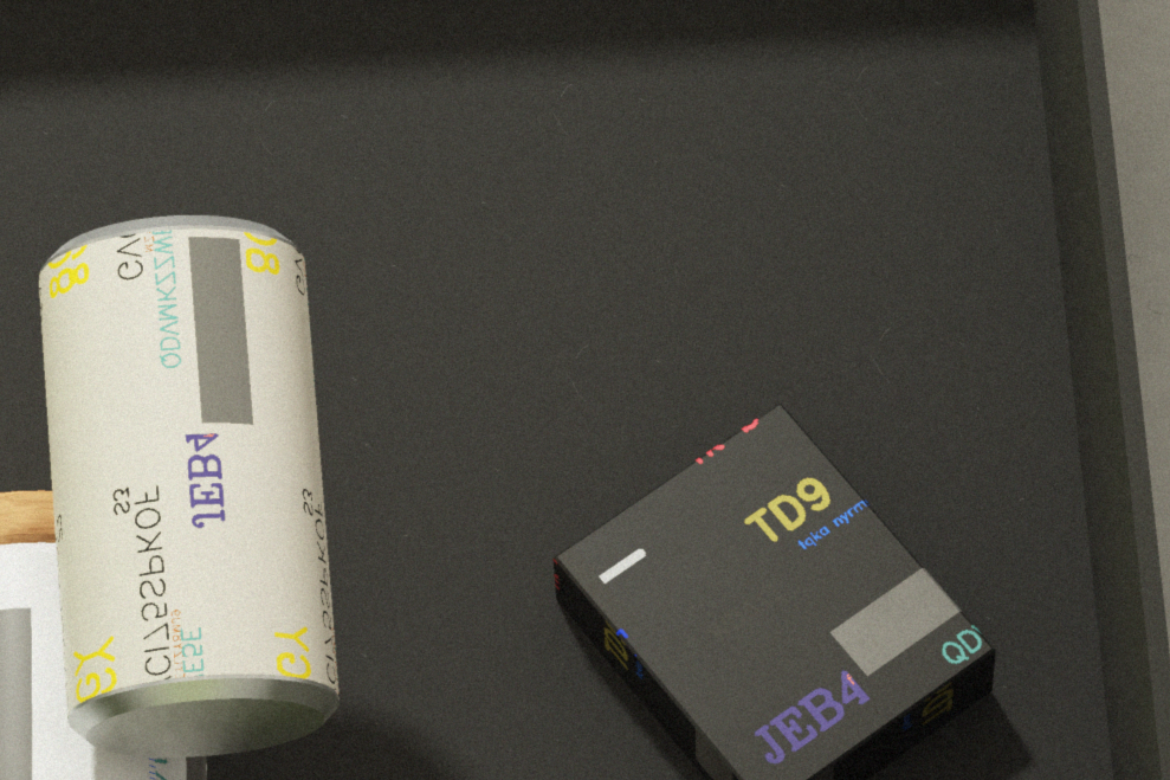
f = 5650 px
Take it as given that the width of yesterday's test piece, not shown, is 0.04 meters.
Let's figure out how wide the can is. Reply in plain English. About 0.07 meters across.
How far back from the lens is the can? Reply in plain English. 1.36 meters.
